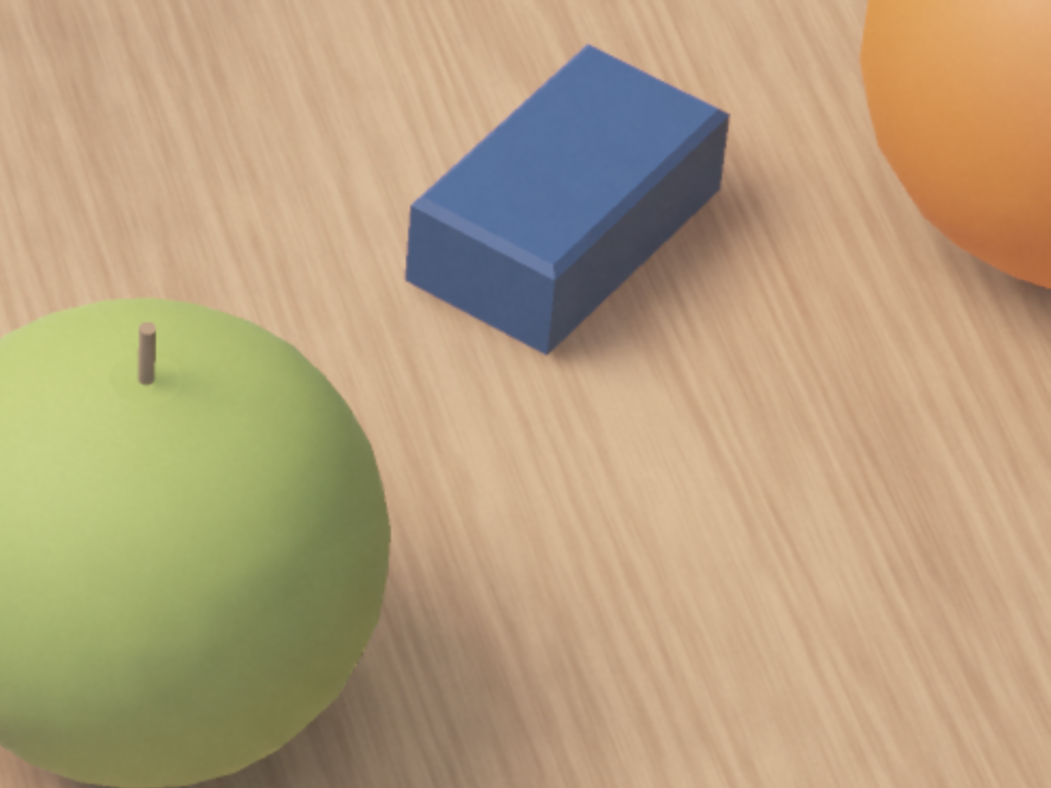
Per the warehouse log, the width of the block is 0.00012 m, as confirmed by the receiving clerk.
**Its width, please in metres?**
0.00012 m can't be right. It looks like about 0.032 m.

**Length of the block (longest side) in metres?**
It's about 0.054 m long.

